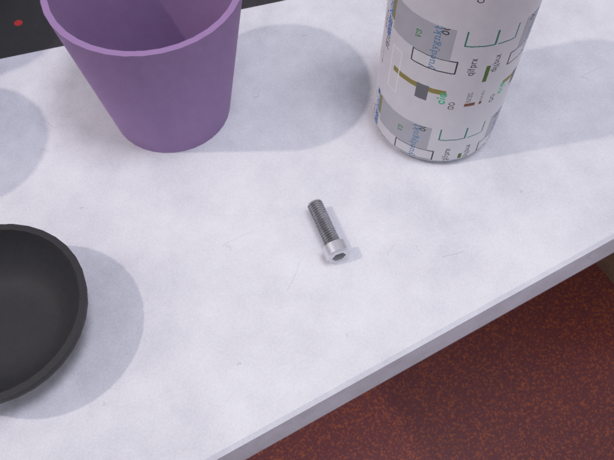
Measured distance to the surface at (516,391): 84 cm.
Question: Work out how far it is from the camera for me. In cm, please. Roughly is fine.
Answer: 84 cm

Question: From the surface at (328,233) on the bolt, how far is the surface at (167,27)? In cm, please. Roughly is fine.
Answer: ~12 cm

